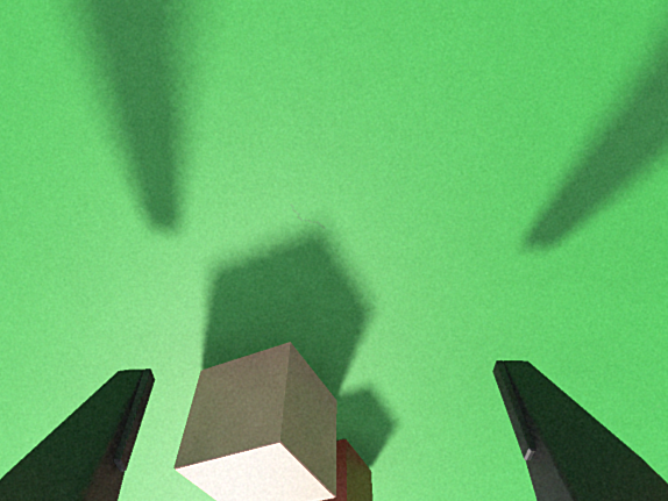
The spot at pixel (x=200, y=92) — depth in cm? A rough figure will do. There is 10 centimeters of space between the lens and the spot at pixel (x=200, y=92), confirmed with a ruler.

10

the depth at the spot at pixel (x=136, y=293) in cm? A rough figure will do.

14

